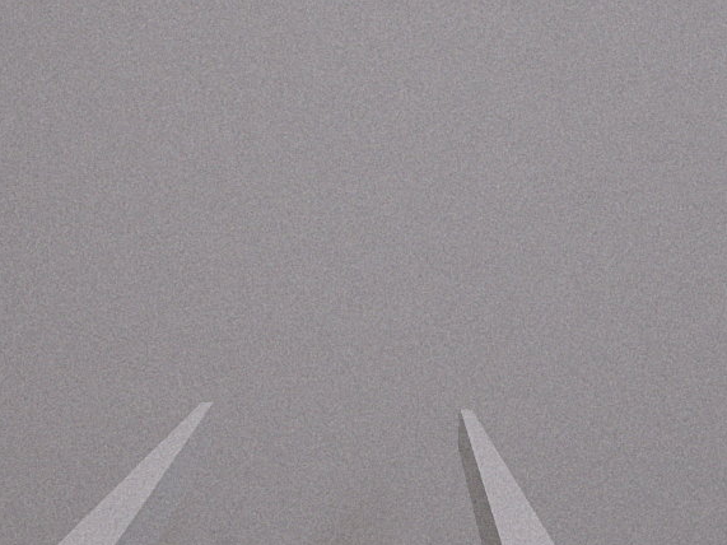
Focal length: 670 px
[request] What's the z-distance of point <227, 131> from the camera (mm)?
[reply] Estimated at 185 mm.
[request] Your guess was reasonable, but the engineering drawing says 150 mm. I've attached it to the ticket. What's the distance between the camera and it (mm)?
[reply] That's given as 150 mm.
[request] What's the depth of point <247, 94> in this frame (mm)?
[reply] Depth: 148 mm.
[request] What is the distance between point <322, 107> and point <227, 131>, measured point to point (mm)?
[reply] Straight line: 22 mm.
